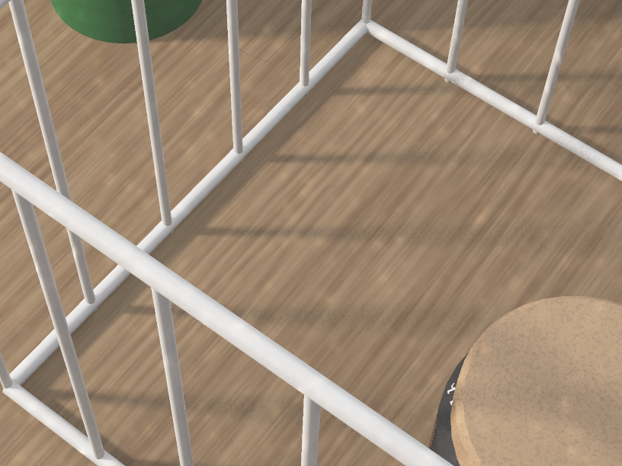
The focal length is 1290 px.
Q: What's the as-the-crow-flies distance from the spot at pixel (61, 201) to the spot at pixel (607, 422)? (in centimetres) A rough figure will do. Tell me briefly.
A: 16 cm or so.
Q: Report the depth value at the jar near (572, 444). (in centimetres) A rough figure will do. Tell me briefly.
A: Around 35 cm.
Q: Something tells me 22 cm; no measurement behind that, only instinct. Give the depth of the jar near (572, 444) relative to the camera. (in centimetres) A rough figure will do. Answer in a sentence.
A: The jar near (572, 444) sits about 35 cm away.
